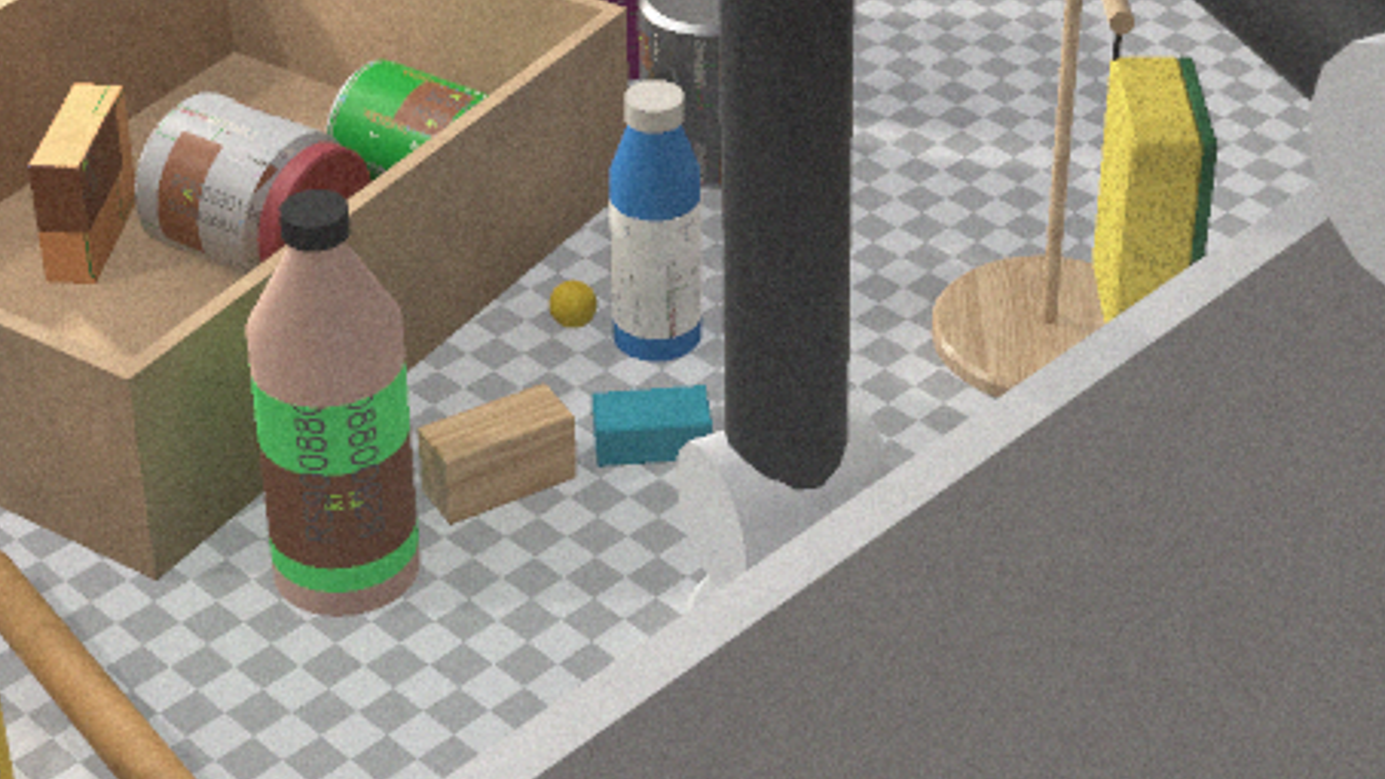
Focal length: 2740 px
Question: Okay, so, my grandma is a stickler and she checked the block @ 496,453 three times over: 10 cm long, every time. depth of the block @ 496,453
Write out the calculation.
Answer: Actual size ≈ 10.0 cm (from the question)
Edge pixels: (423, 480), (572, 426)
Size in pixels = √((572 - 423)² + (480 - 426)²) = 158 px
Depth = focal length · actual size / size in pixels = 2740 · 10.0 / 158 = 173.4 cm
